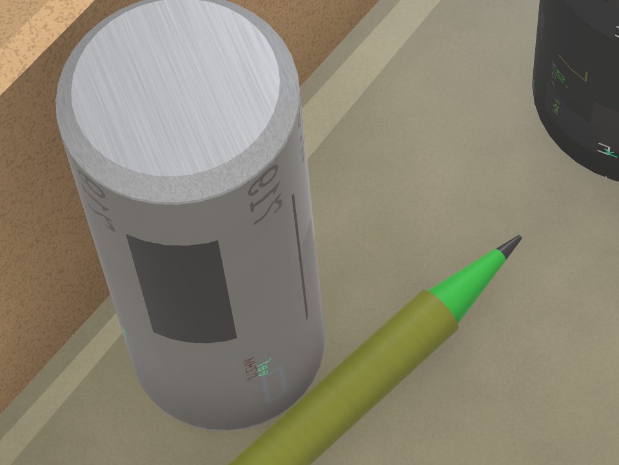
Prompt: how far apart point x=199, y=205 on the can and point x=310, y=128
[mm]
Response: 160 millimeters

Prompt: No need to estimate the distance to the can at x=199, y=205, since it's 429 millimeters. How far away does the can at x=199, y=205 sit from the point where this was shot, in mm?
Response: 429 millimeters

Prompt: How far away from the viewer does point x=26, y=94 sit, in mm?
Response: 464 millimeters

